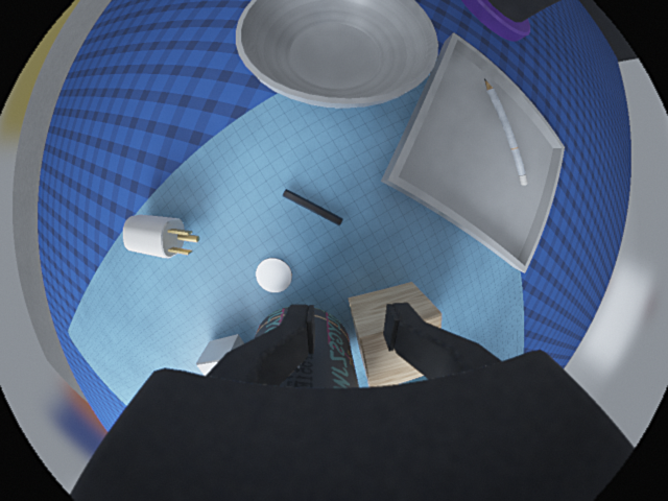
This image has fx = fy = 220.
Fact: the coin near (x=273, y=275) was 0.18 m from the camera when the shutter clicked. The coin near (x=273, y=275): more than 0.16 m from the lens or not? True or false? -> True.
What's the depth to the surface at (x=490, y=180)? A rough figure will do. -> About 0.17 m.
